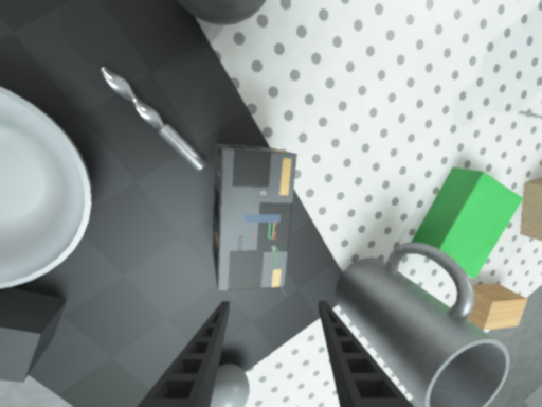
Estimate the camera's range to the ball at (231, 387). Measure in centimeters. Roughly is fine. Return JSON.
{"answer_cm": 22}
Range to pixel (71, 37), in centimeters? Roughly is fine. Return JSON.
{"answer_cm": 17}
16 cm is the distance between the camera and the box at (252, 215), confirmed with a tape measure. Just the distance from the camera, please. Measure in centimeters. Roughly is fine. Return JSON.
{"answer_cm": 16}
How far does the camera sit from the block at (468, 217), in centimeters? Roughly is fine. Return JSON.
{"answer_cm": 25}
